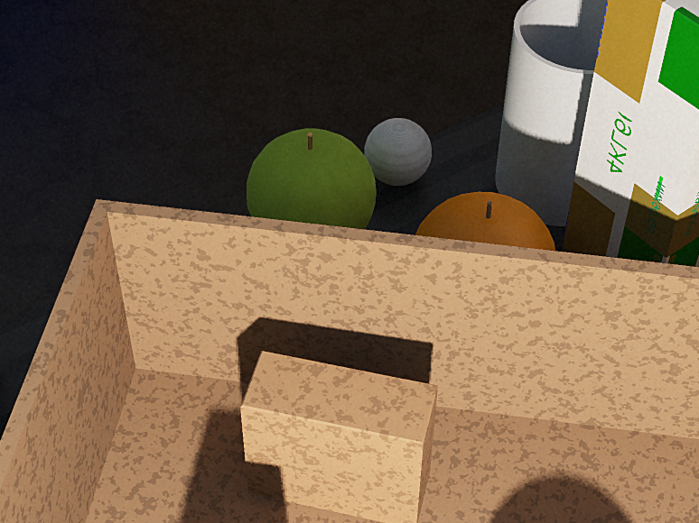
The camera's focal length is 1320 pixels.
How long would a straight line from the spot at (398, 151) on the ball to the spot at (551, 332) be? Roughly 7.2 in.
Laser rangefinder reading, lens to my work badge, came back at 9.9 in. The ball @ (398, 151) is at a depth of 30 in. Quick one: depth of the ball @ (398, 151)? 30 in.
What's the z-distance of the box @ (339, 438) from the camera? Roughly 23.1 in.
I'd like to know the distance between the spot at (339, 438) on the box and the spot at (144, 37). Roughly 64.1 in.
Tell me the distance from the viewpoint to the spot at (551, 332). Roughly 24.5 in.
